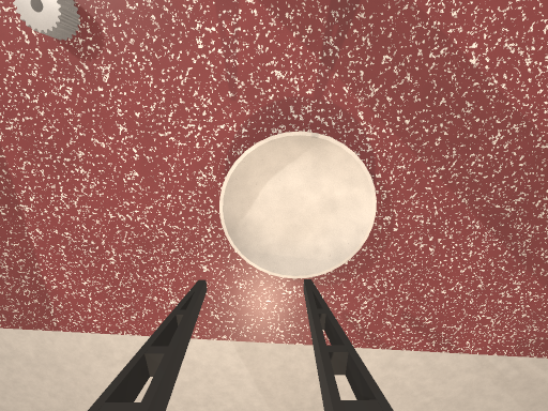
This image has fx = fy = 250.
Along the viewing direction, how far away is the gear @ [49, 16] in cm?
18.3

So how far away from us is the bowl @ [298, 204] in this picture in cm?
24.1

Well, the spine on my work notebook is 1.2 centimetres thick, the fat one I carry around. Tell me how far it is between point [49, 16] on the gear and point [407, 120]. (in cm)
29.4

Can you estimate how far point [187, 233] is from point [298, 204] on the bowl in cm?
12

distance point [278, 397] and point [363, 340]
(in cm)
153.6

